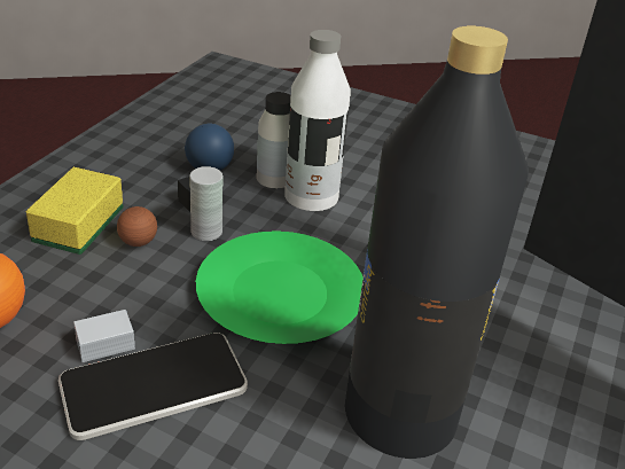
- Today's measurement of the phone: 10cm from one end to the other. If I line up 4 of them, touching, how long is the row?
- 40cm
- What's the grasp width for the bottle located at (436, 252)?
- 6.1cm
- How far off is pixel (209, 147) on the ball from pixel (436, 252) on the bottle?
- 30.6cm
